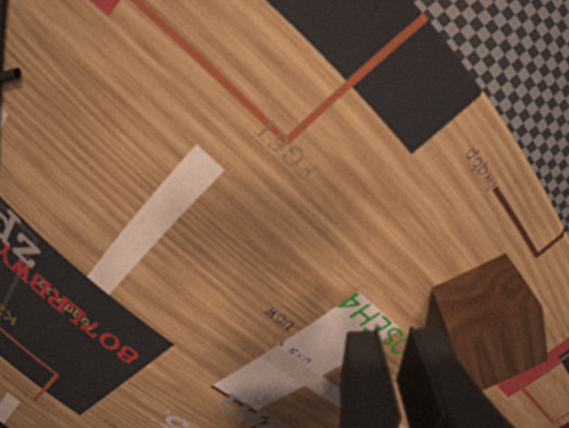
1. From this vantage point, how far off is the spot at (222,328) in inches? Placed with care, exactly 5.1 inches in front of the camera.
The answer is 5.1 inches.
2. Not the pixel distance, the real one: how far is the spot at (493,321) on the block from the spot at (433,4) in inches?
I get 27.9 inches.
